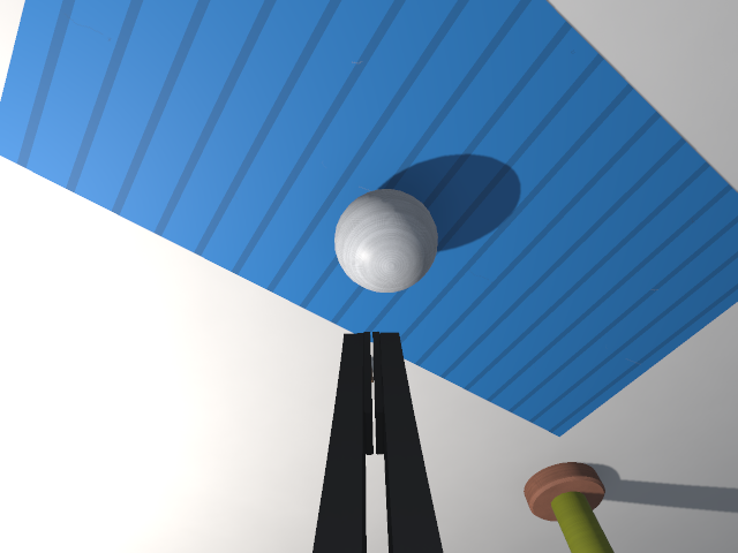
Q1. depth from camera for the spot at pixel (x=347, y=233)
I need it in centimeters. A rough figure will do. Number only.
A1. 26

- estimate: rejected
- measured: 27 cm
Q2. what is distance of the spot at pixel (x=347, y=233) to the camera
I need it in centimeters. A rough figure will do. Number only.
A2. 27

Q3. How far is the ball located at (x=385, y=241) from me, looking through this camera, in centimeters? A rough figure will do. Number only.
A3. 26

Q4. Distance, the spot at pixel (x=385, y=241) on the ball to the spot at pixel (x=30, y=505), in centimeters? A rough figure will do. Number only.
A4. 55

